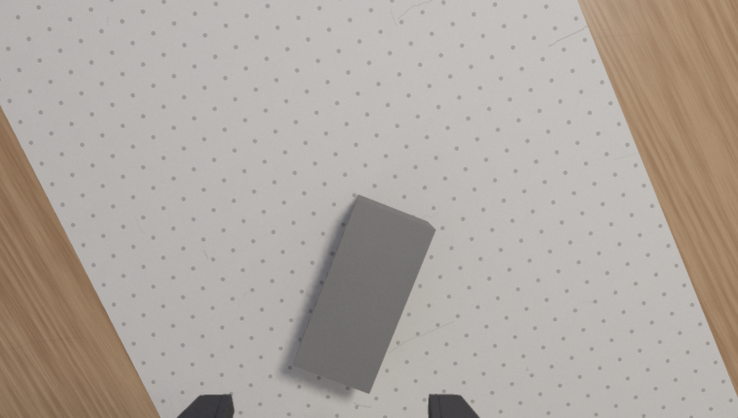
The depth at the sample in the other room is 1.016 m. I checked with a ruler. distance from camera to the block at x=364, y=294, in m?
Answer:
The camera is separated from the block at x=364, y=294 by 0.204 m.
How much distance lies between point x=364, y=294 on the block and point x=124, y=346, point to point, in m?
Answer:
Taking depth into account, point x=364, y=294 on the block and point x=124, y=346 are 0.11 m apart.
